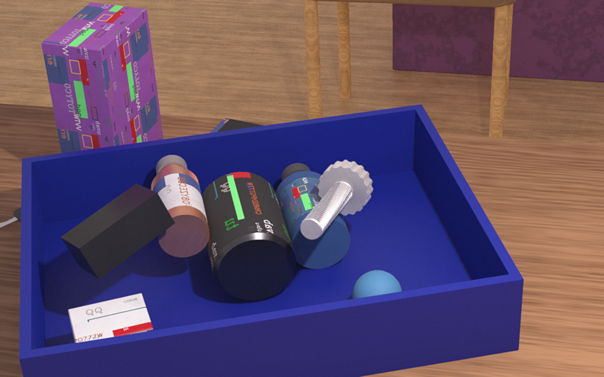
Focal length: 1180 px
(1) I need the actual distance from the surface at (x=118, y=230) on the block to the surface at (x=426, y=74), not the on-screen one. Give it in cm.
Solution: It comes to 206.9 cm.
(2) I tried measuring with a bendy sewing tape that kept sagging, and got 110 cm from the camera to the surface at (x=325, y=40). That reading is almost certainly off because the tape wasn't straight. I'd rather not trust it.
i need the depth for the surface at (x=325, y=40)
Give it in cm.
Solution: It's roughly 317.4 cm from the lens.
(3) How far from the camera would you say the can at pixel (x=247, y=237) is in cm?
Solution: 101.5 cm.
